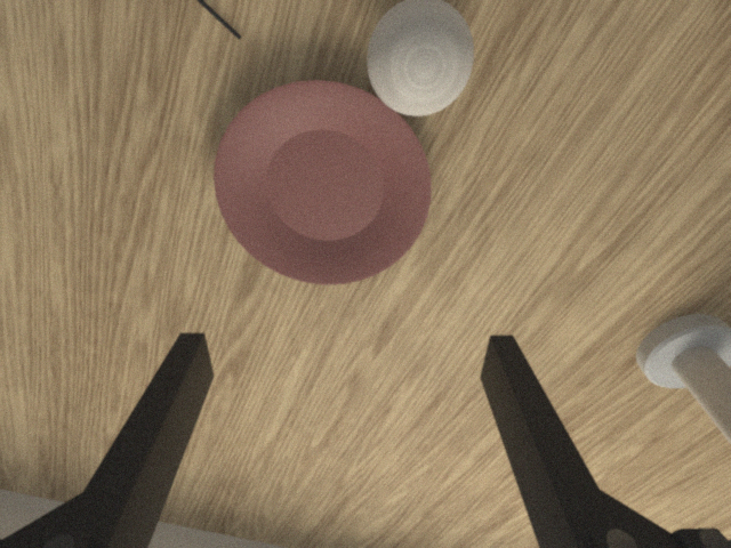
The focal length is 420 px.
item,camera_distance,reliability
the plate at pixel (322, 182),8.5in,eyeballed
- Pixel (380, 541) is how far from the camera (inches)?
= 27.5
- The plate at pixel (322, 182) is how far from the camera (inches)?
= 13.5
